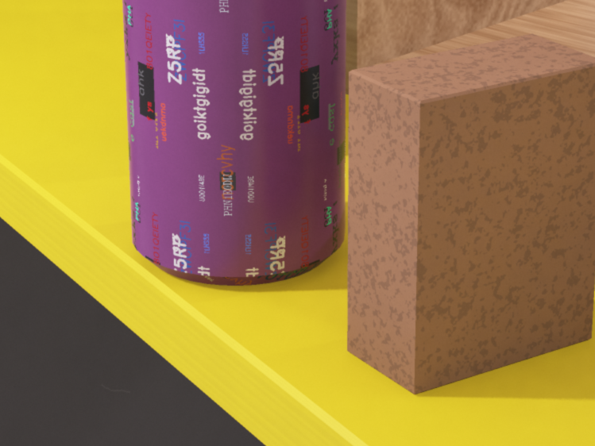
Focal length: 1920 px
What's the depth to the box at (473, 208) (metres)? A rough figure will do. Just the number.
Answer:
0.59
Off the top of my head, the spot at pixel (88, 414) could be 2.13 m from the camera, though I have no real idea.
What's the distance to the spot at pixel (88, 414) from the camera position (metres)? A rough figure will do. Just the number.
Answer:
1.28
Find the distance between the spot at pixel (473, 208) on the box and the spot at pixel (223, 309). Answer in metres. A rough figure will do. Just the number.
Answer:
0.11
